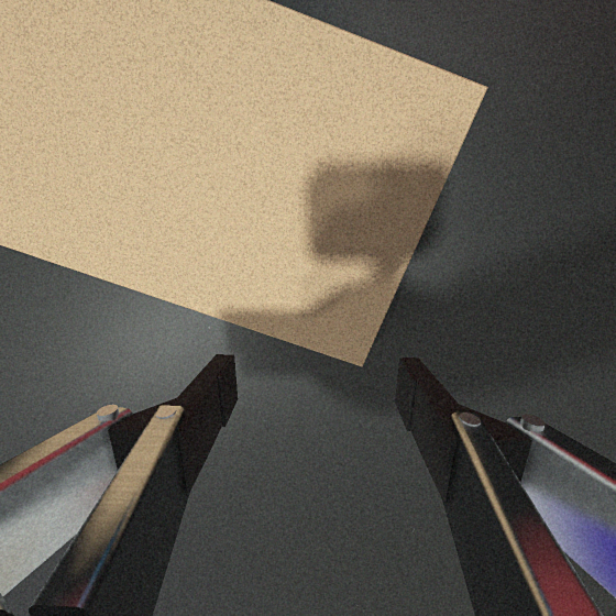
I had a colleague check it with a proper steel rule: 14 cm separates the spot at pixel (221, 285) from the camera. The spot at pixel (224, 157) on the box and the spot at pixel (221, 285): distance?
5.6 cm
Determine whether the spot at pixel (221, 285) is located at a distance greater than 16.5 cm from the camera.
no
